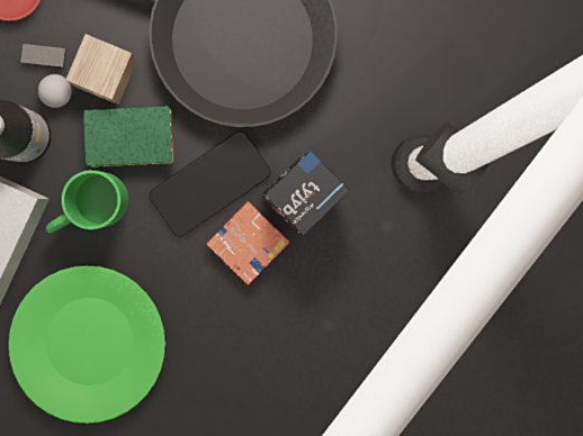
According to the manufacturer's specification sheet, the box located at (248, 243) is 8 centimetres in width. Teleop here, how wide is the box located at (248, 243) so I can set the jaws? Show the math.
Real size ≈ 8.0 cm (your figure)
No estimate is needed, so the answer is 8.0 cm.
